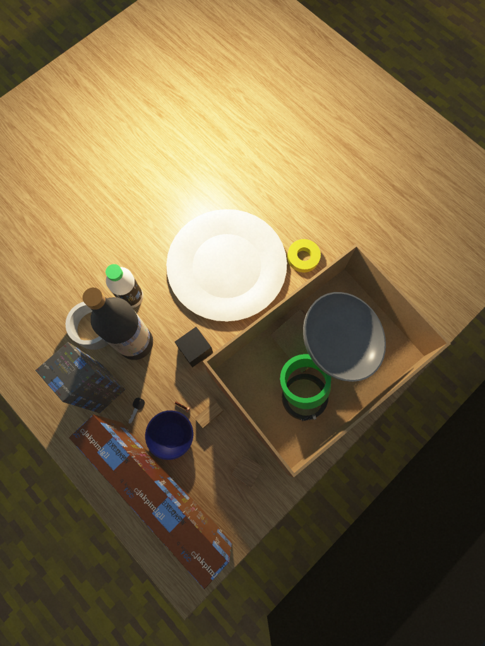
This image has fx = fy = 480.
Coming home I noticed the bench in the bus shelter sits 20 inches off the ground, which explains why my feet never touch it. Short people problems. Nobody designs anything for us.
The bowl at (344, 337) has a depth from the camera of 37 inches.
